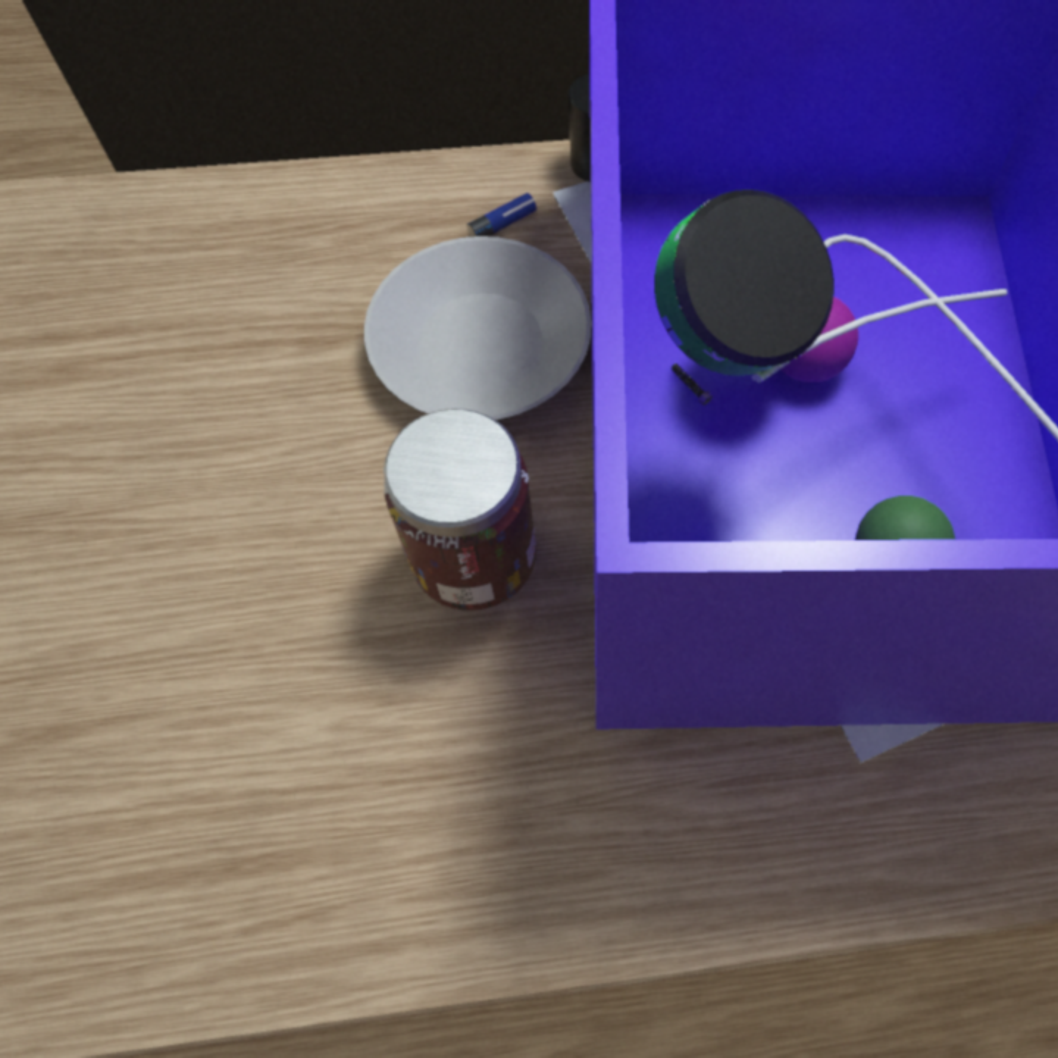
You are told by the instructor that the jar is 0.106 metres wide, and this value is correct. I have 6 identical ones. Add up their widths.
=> That would be 0.636 metres.
